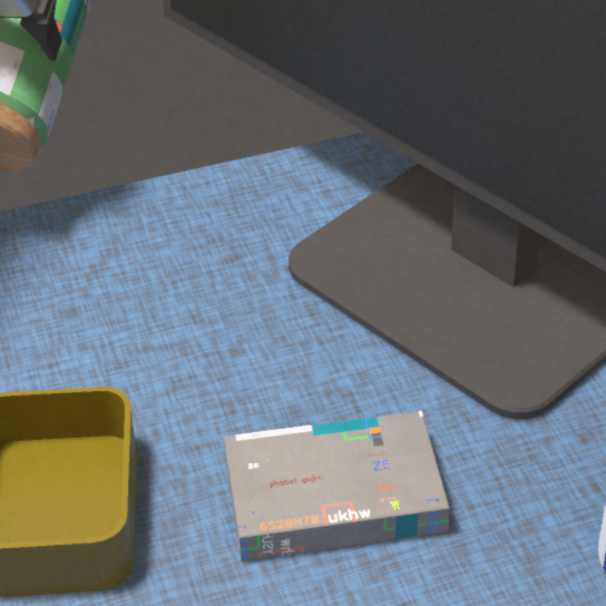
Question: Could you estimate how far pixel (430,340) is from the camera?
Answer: 104 cm or so.

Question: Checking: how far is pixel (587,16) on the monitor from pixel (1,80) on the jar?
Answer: That's roughly 39.1 cm.

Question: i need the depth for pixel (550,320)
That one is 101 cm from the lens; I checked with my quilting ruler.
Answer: The camera is 101 cm from pixel (550,320).

